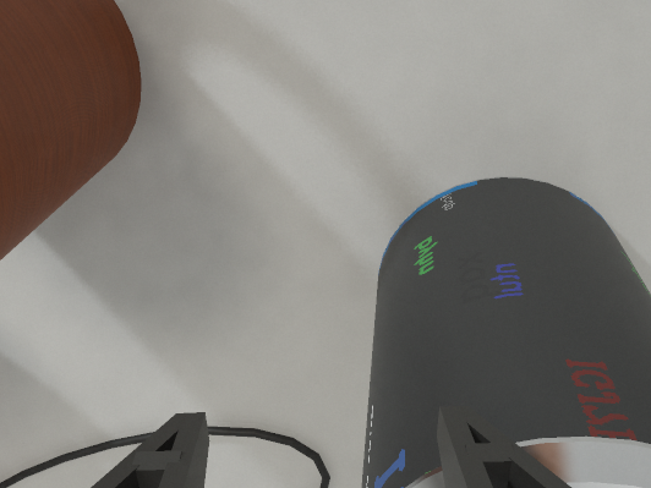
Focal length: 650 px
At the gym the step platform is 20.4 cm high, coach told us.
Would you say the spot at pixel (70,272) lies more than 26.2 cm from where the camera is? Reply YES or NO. NO
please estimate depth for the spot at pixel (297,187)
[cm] 19.9 cm
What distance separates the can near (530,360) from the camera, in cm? 11.5 cm
